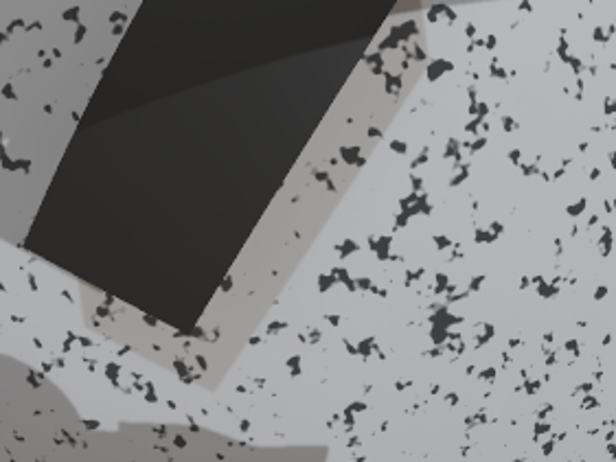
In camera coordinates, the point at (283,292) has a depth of 171mm.
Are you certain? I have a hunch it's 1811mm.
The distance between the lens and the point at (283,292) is 171mm.
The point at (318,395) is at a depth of 182mm.
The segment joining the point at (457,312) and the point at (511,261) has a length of 24mm.
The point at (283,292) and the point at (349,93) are 61mm apart.
